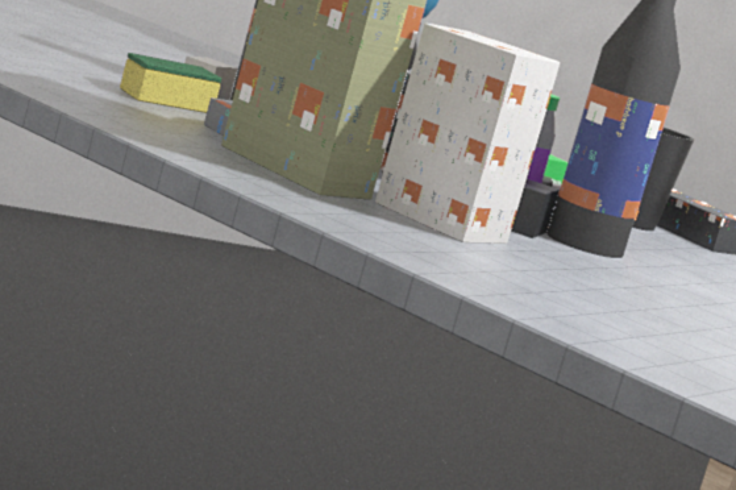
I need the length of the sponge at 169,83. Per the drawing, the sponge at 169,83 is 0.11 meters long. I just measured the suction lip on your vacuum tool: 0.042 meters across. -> 0.11 meters
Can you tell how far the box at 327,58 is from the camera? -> 1.5 meters
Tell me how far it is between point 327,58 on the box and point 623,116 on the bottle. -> 0.31 meters
